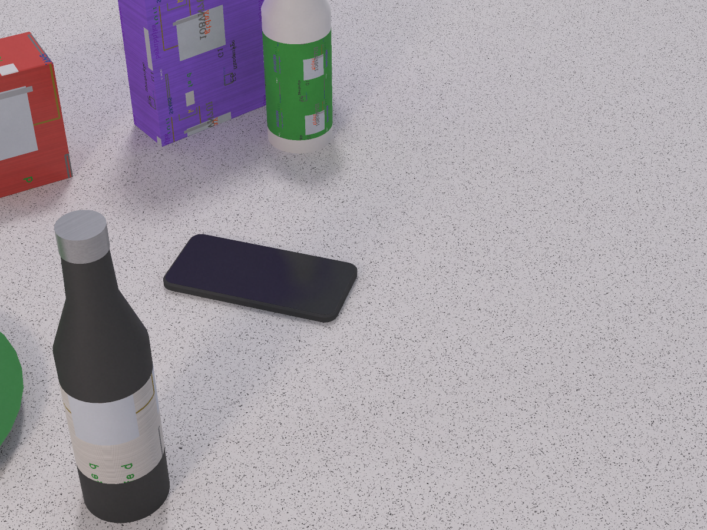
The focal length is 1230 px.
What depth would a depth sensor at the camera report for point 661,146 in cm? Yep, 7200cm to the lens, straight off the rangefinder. 7200cm can't be right. It looks like about 119.9cm.
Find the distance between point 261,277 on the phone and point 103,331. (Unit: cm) About 29.8cm.
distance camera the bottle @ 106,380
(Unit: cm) About 75.4cm.
